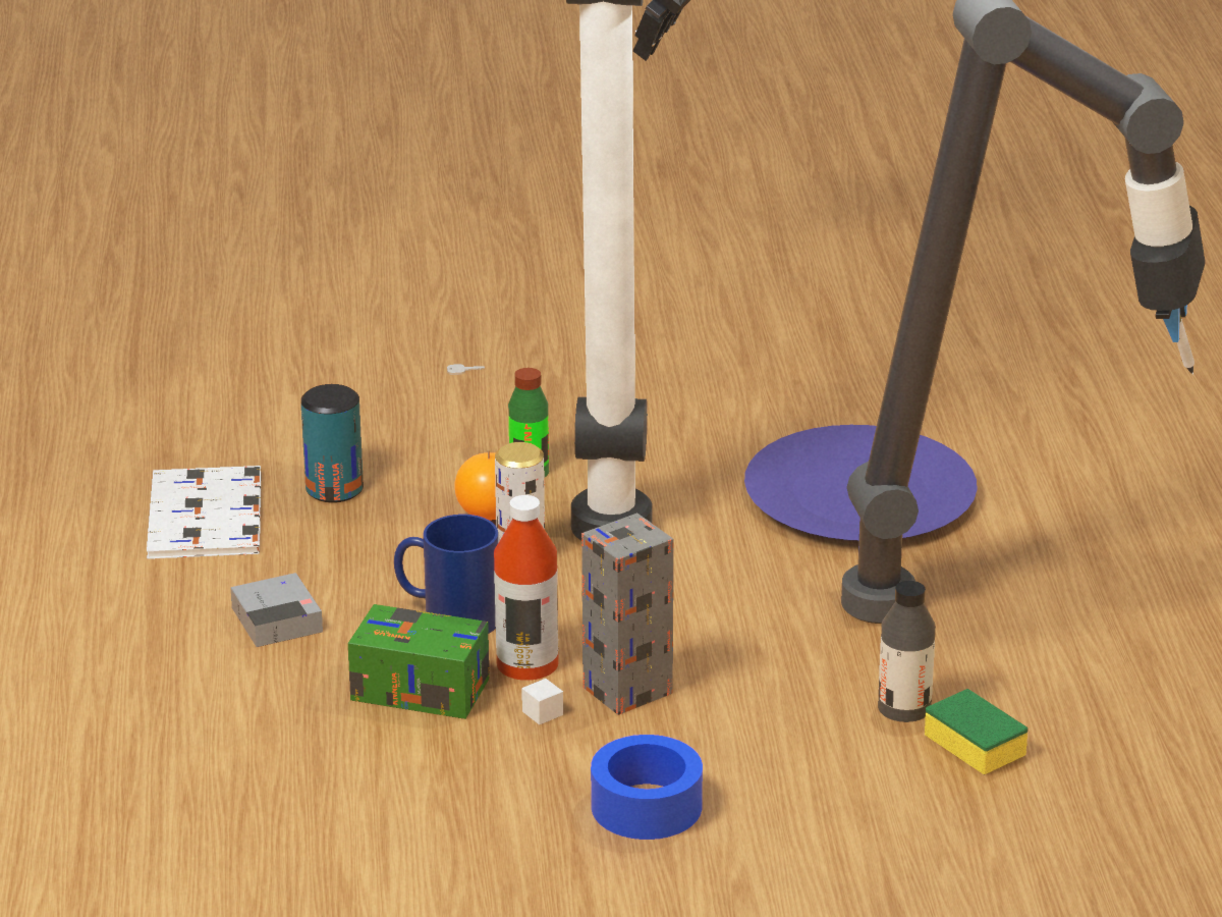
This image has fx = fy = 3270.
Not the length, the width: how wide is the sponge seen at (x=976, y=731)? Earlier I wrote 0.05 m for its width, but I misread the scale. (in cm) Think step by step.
Distance ≈ 326.6 cm
Edges: (958, 757), (992, 705)
Size in pixels = √((992 − 958)² + (757 − 705)²) = 62 px
Real size = distance × size in pixels / focal length = 326.6 × 62 / 3270 = 6.2 cm
